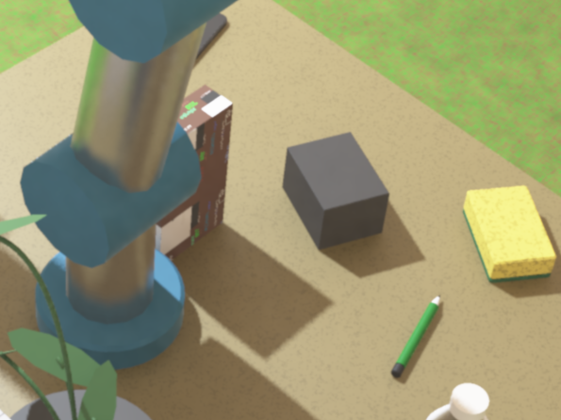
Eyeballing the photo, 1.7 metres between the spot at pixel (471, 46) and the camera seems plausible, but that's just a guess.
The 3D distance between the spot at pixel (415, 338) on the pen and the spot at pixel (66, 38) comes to 0.6 metres.
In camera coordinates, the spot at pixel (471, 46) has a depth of 2.8 metres.
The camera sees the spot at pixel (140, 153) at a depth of 1.3 metres.
